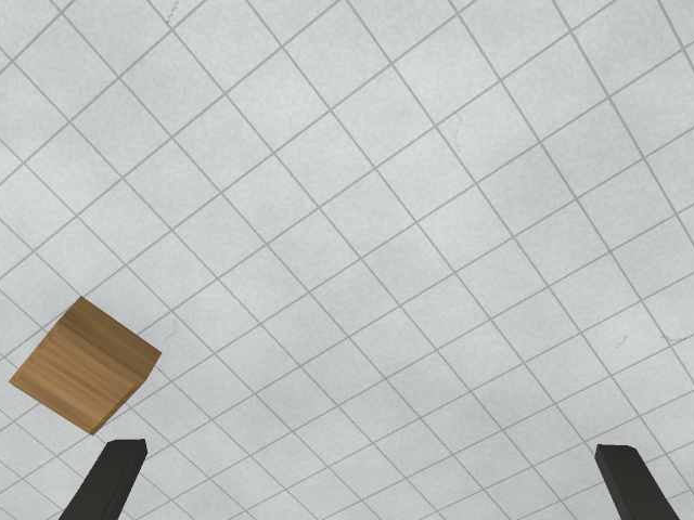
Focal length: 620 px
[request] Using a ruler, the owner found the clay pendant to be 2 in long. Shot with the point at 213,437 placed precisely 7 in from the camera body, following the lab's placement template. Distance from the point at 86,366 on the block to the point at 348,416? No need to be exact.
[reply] I get 3 in.
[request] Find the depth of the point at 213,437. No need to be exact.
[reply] The camera is 7 in from the point at 213,437.
